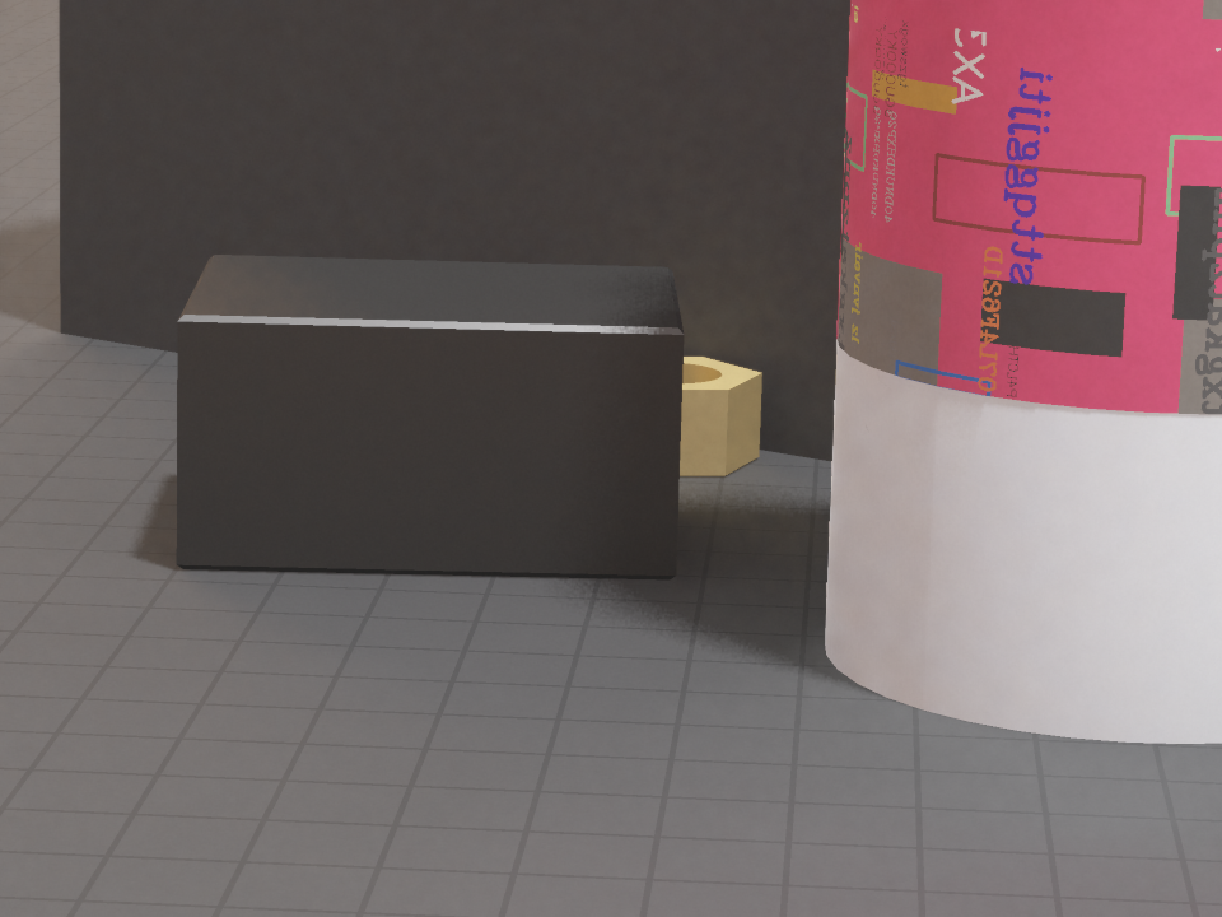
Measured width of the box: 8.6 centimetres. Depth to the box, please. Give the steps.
Actual span = 8.6 cm (given)
Edge pixels: (178, 411), (680, 422)
Apparent span = sqrt((680 - 178)^2 + (422 - 411)^2) = 502 px
Focal length: about 3840 px
Depth = focal length * actual span / apparent span = 3840 * 8.6 / 502 = 65.8 cm
